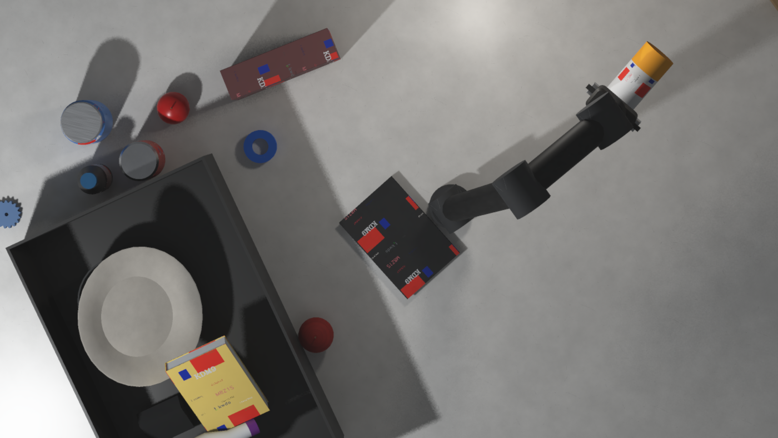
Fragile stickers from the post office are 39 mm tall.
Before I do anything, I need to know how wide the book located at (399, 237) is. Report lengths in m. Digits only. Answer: 0.13
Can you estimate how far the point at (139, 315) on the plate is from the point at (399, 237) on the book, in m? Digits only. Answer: 0.52
